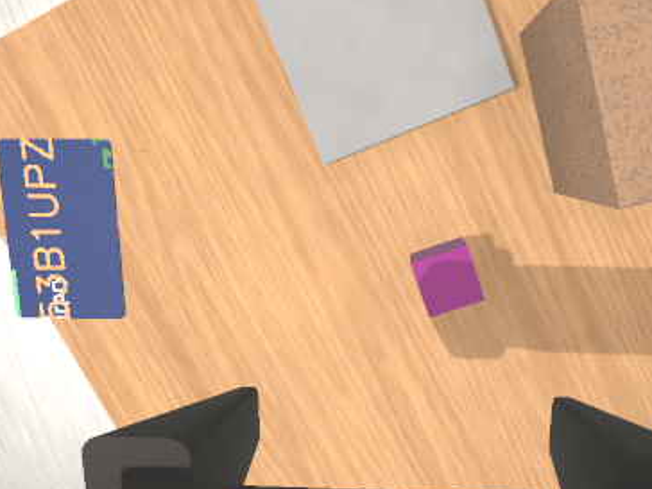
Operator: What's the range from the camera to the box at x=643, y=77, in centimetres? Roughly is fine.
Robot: The depth is 16 cm.
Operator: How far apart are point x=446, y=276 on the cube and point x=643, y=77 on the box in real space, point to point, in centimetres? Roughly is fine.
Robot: ~11 cm
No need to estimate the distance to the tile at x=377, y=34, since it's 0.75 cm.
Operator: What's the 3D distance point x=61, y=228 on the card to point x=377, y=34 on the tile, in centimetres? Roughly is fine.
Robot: The distance is about 17 cm.
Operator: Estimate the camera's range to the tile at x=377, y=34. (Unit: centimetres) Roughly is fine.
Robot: 0.75 cm can't be right. It looks like about 24 cm.
